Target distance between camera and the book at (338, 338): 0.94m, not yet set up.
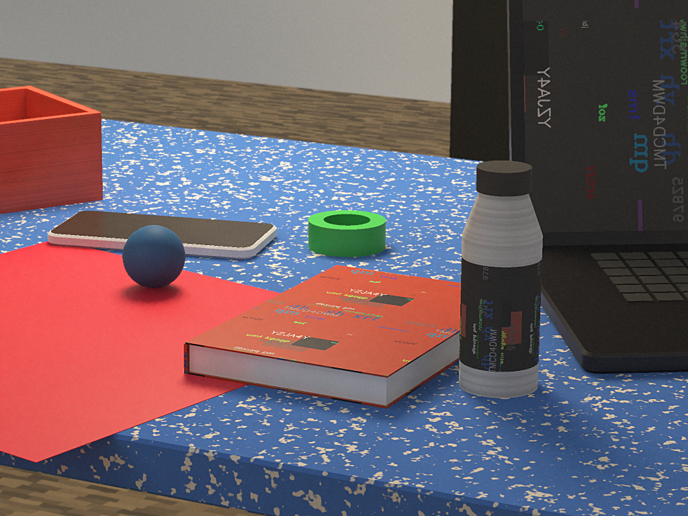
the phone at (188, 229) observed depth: 1.53m
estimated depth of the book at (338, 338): 1.26m
